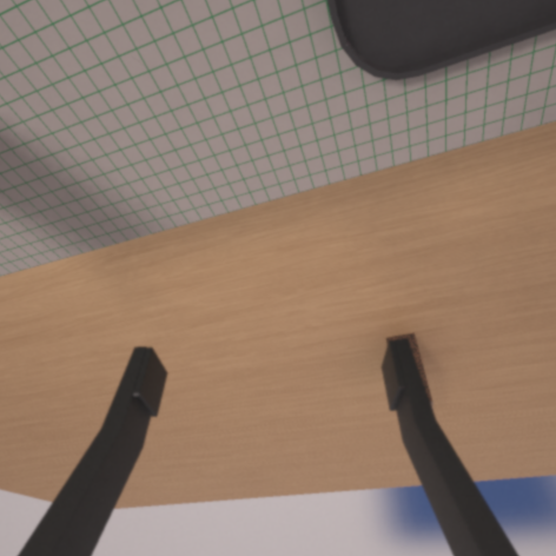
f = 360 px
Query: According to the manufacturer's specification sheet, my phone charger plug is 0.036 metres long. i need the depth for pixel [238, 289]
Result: 1.422 metres
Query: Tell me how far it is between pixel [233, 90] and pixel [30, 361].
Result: 2.114 metres
